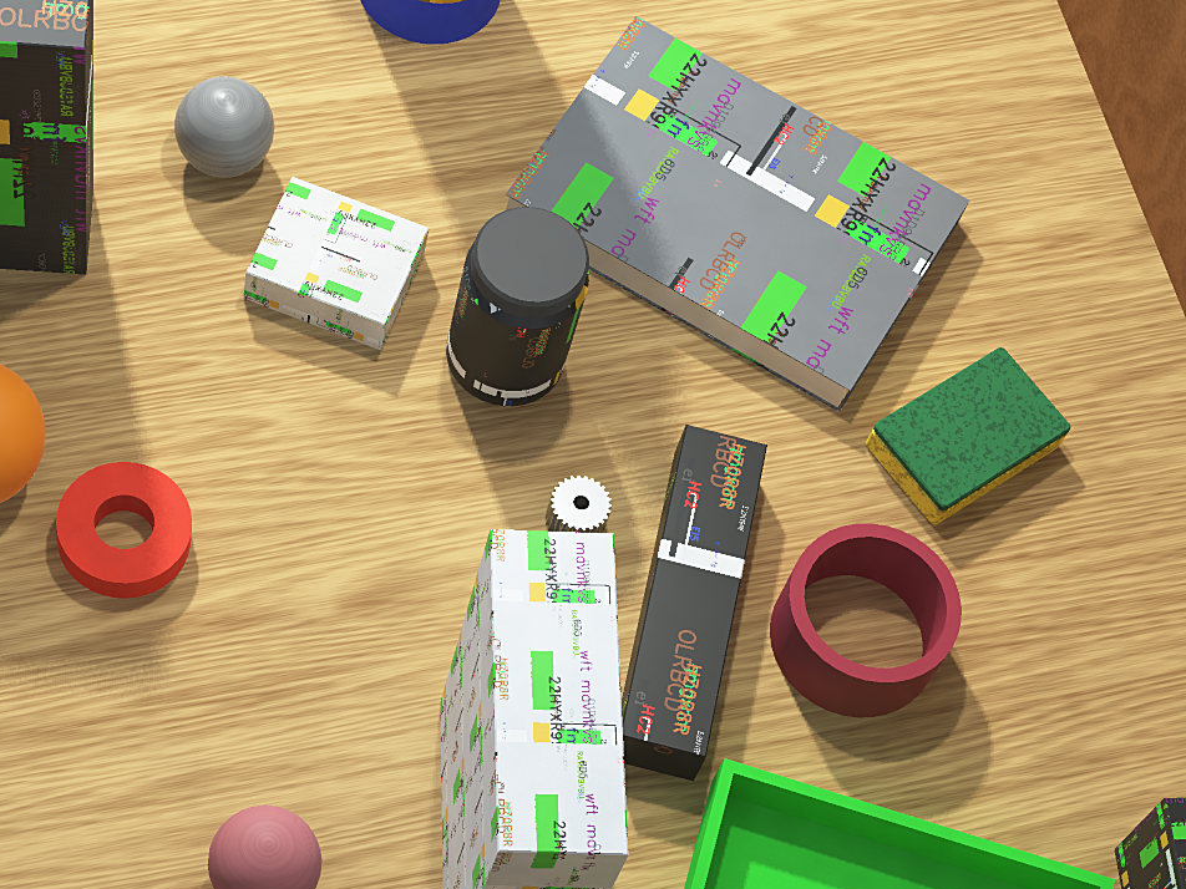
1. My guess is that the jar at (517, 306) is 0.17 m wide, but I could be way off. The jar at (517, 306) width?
~0.06 m
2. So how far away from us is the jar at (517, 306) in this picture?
~1.45 m
